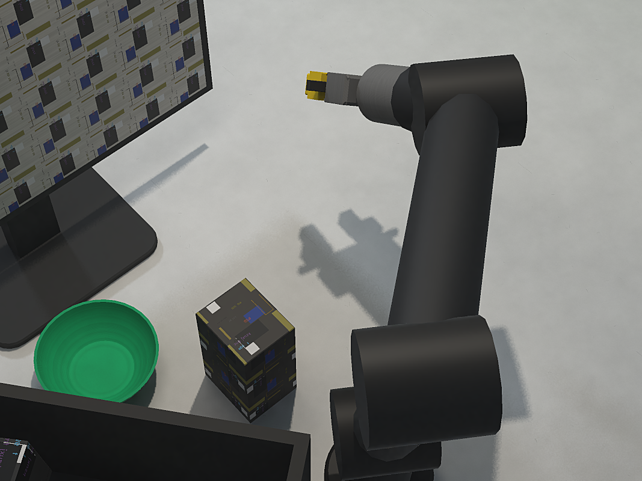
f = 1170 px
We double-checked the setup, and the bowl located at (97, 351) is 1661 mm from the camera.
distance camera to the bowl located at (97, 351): 1661 mm
